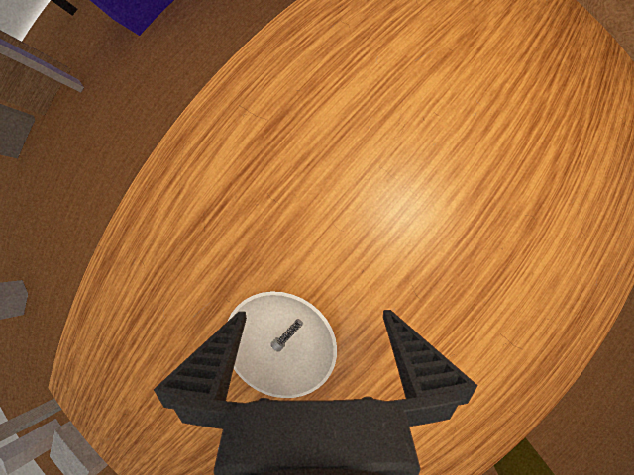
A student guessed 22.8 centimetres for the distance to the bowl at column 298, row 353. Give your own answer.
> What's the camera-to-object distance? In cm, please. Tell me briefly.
Estimated at 25.8 centimetres.
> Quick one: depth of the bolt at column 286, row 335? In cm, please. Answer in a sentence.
It's about 25 centimetres away.
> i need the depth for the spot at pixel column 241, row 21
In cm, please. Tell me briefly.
Somewhere near 100.4 centimetres.
